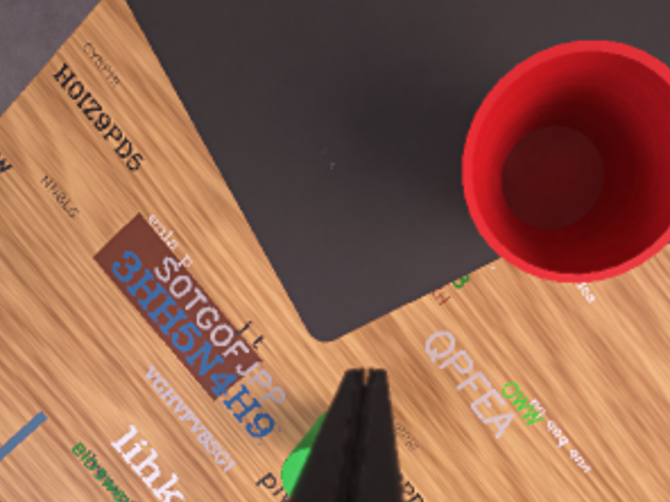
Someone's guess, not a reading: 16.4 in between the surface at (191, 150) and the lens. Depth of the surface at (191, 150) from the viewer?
Somewhere near 11.7 in.
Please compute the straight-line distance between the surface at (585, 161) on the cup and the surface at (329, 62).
roughly 5 in
